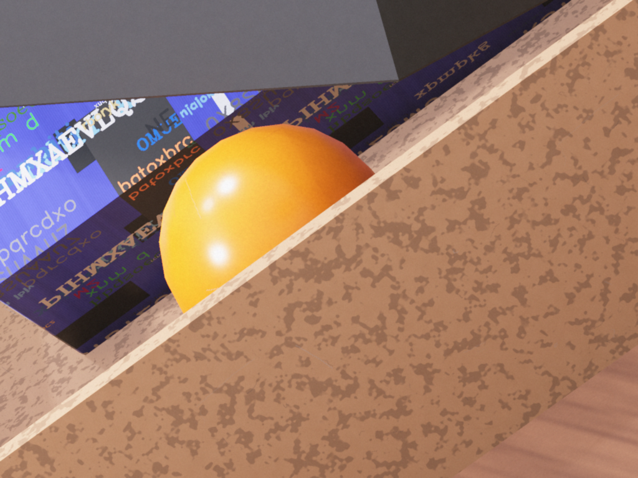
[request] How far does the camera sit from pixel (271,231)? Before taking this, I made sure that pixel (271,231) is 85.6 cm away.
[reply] The camera is 85.6 cm from pixel (271,231).
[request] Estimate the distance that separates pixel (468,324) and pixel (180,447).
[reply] I get 8.4 cm.
